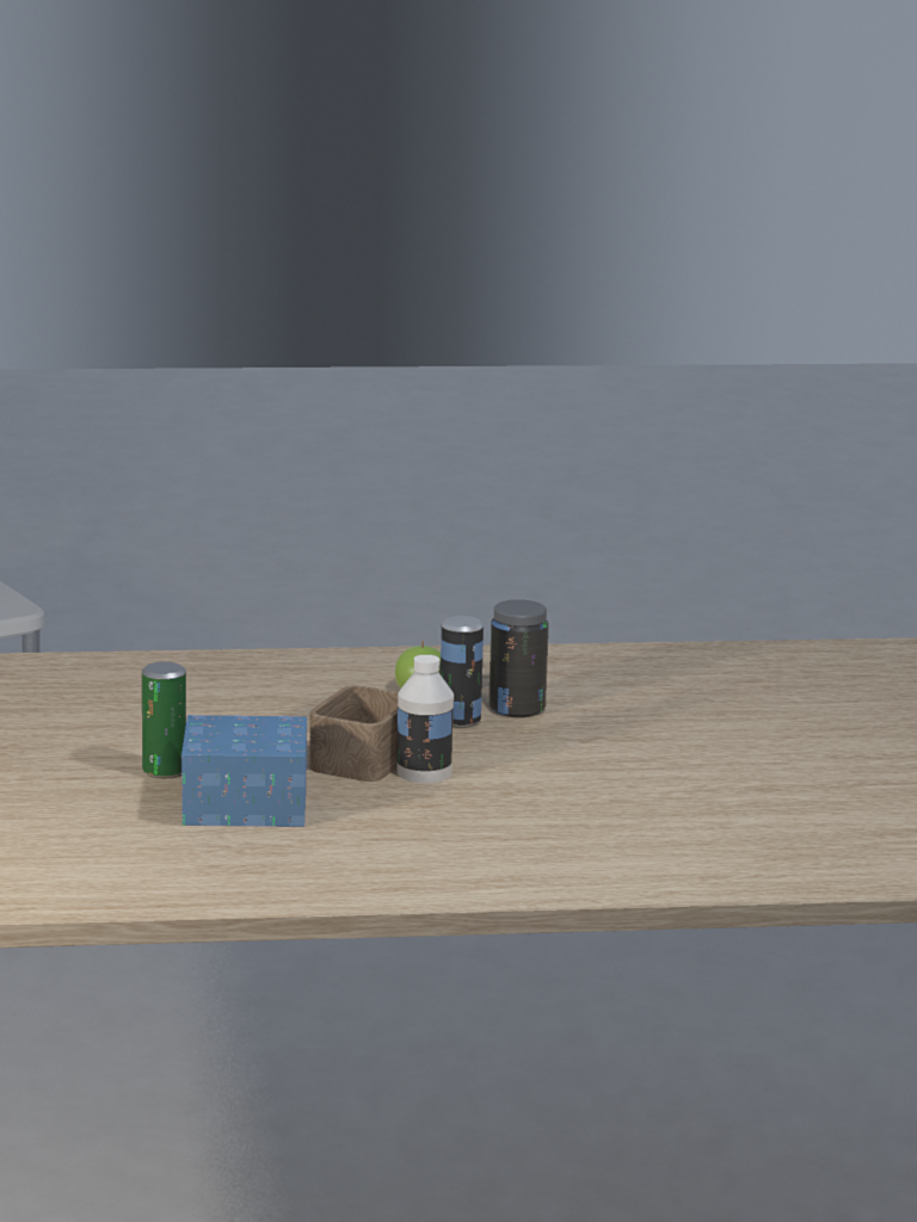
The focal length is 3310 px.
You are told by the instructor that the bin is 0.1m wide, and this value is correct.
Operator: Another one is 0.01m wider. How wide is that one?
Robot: 0.11m
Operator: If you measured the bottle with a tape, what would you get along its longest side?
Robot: 0.15m
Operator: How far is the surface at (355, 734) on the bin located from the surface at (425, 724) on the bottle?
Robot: 0.08m
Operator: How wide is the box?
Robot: 0.14m
